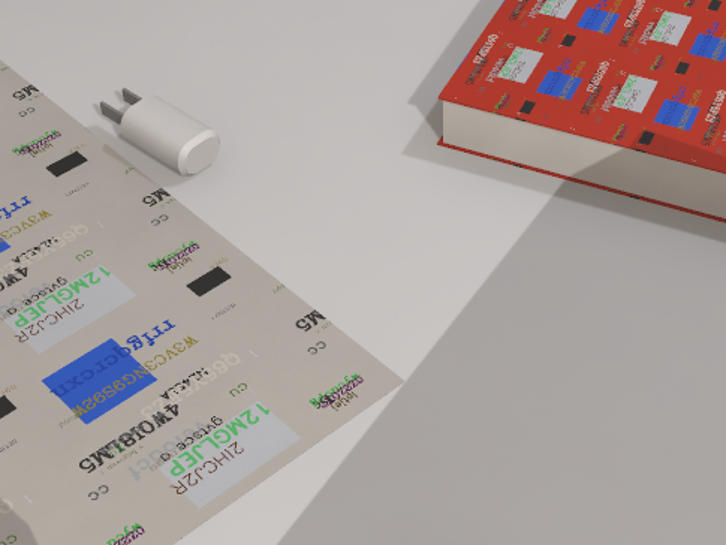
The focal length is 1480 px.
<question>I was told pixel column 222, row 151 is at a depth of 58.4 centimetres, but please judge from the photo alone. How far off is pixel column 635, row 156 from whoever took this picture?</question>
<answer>60.4 centimetres</answer>
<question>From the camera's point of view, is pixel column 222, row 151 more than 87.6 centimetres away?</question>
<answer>No</answer>
